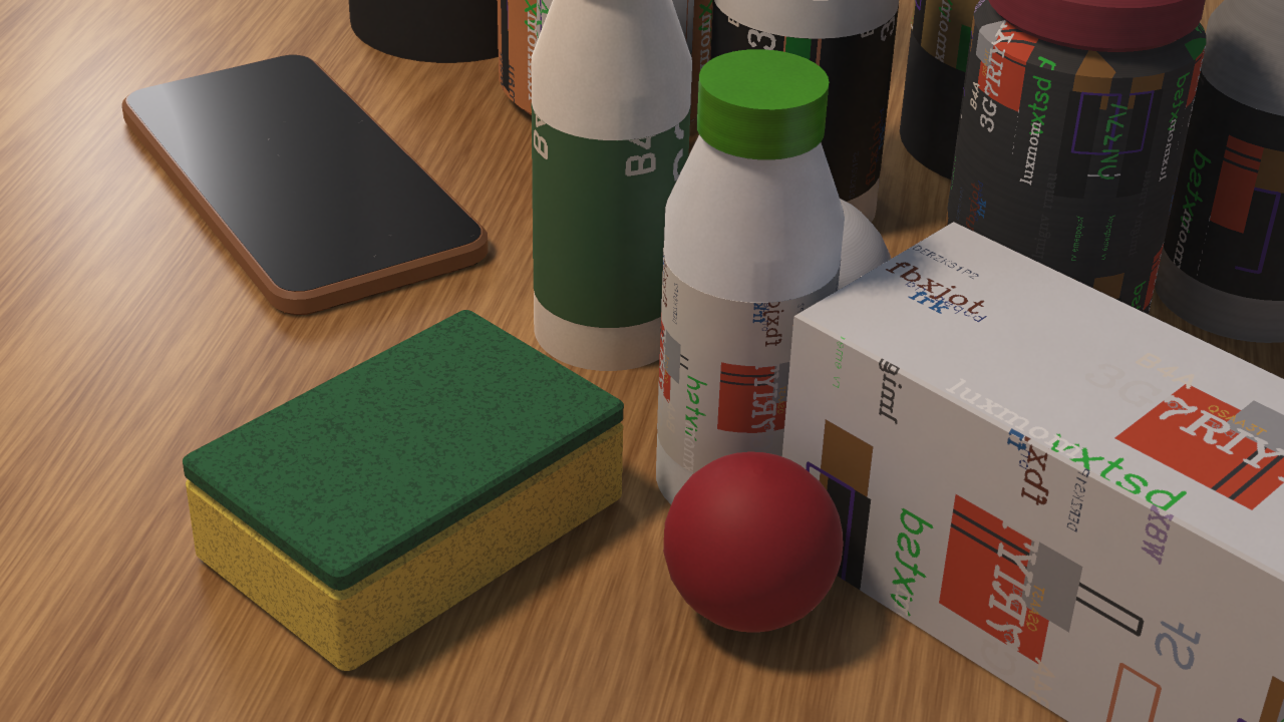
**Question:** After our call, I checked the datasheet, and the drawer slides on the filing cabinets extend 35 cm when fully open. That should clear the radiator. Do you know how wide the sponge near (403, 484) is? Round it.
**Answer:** Approximately 7 cm

